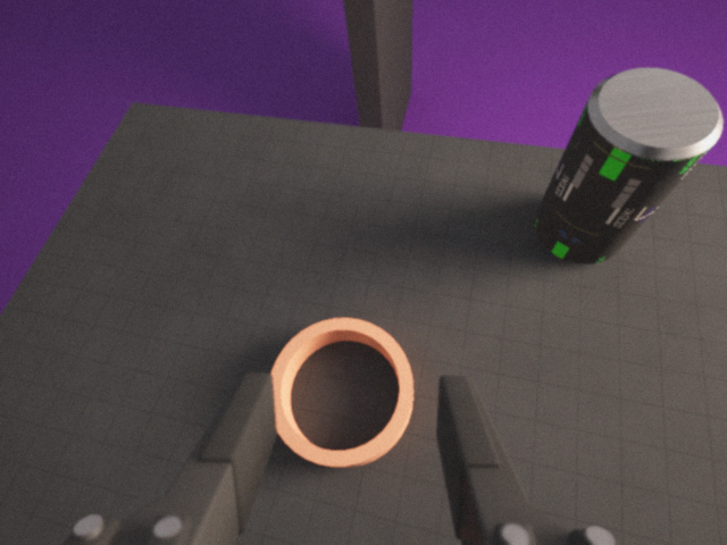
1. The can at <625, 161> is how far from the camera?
Roughly 22.8 cm.
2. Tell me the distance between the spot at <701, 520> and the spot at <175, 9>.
Roughly 259.5 cm.
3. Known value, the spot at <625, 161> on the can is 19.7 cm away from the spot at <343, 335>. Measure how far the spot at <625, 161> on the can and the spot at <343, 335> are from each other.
19.7 cm.
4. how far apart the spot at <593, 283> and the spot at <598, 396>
Roughly 8.2 cm.
